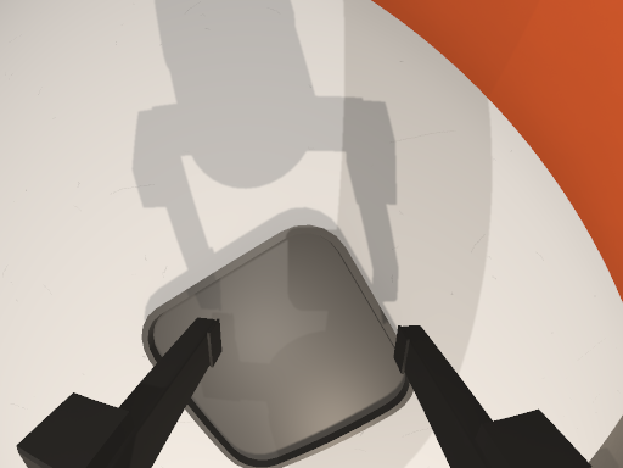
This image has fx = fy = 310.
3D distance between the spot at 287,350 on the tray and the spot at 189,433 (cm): 9.6
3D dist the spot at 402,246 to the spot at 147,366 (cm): 17.2
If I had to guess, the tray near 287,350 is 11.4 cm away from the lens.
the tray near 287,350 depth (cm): 16.2
